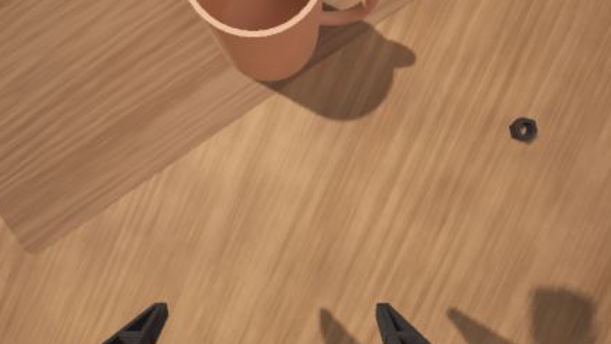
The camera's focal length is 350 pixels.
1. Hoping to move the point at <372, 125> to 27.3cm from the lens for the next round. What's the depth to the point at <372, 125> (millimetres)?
282 millimeters
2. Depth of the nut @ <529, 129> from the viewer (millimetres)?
280 millimeters
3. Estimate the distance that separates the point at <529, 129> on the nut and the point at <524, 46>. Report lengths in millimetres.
67 millimeters
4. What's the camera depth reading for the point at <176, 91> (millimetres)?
278 millimeters
